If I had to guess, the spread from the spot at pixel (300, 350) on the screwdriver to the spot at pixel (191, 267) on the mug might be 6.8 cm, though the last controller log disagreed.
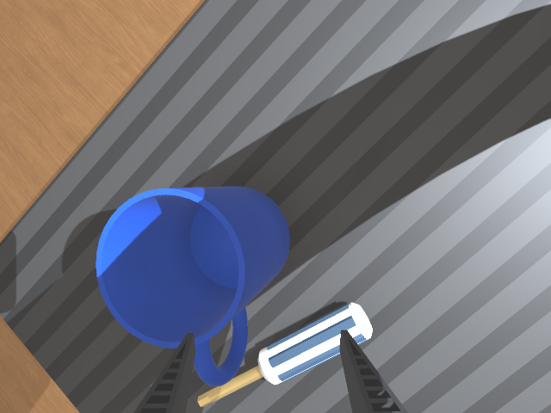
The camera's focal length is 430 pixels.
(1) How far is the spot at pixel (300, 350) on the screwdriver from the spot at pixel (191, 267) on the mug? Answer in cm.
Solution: Just about 9.4 cm.
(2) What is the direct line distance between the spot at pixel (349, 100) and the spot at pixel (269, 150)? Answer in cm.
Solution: About 6.3 cm, straight-line.
